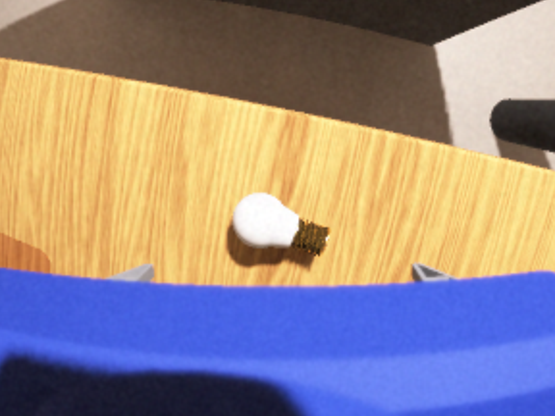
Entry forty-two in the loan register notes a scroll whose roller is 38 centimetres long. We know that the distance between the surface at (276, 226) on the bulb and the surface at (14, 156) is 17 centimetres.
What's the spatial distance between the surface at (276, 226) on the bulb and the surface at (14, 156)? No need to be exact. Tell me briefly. It's 17 centimetres, as stated.
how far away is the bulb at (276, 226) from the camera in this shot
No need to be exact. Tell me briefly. It's 20 centimetres away.
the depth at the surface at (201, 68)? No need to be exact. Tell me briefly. 78 centimetres from the camera.
